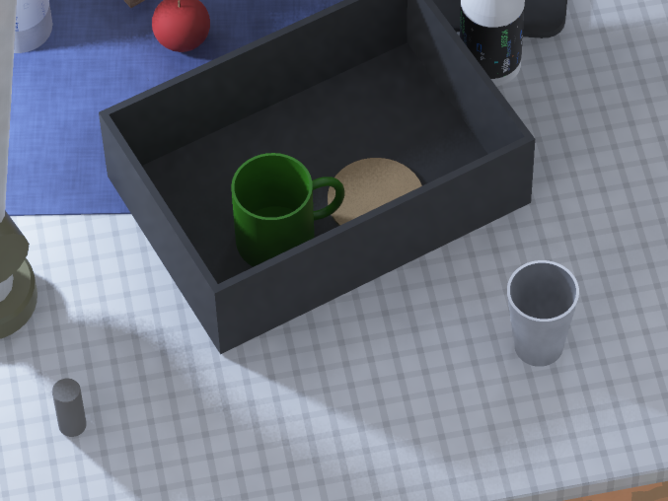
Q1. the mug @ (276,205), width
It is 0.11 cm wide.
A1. Roughly 0.11 meters. The 0.11 cm figure must have the wrong number or unit.

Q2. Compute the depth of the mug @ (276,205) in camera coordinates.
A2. about 3.19 meters

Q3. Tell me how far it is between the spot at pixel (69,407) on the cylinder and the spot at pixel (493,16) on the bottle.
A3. about 0.63 meters

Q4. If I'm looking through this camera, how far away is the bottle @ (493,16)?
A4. about 3.18 meters

